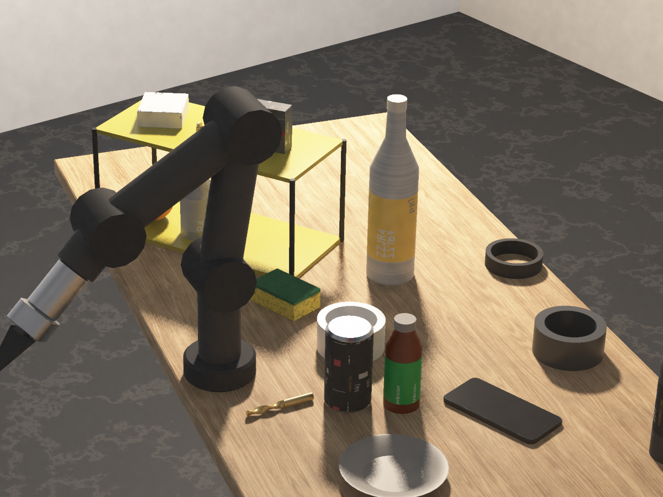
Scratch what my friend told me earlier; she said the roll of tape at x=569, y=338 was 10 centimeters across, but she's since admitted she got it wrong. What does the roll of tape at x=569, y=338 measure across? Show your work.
Distance ≈ 244.6 cm
Endpoints: (533, 335), (604, 341)
Size in pixels = sqrt((604 - 533)^2 + (341 - 335)^2) = 71 px
Focal length ≈ 1690 px
Physical size = distance * size in pixels / focal length = 244.6 * 71 / 1690 = 10.3 cm
